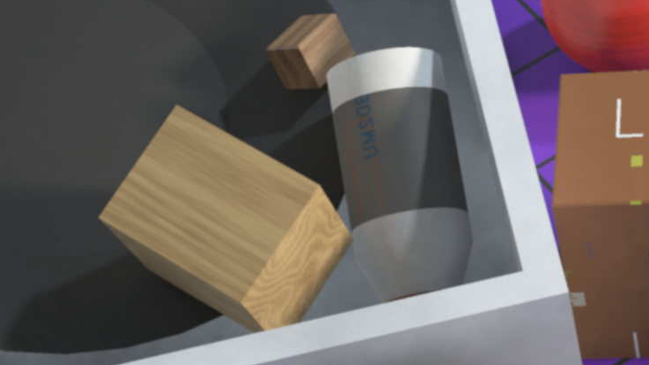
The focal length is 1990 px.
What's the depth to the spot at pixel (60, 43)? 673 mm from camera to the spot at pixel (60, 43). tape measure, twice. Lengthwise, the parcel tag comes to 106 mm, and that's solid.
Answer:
673 mm
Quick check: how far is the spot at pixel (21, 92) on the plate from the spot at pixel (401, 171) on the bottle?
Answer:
about 135 mm
